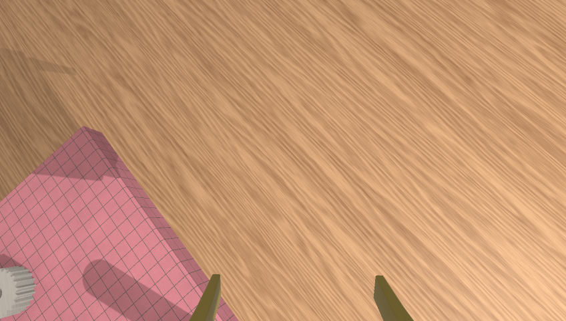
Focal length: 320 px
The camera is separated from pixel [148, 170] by 112.3 cm.
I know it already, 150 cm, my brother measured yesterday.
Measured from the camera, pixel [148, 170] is 150 cm away.
